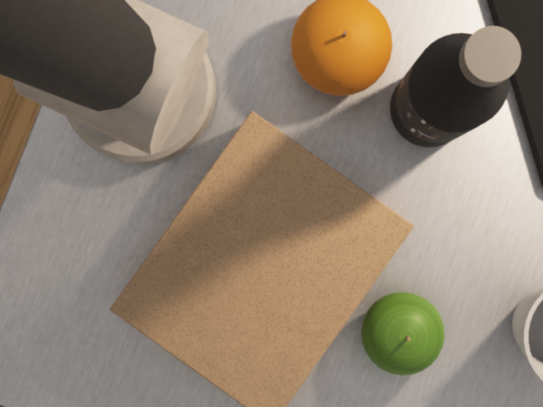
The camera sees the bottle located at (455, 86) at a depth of 22.2 inches.
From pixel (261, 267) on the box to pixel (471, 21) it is 9.8 inches.
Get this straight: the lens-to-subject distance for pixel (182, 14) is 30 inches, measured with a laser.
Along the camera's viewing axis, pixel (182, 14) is 30 inches out.
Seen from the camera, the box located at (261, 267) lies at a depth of 27.5 inches.
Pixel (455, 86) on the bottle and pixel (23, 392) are 16.1 inches apart.
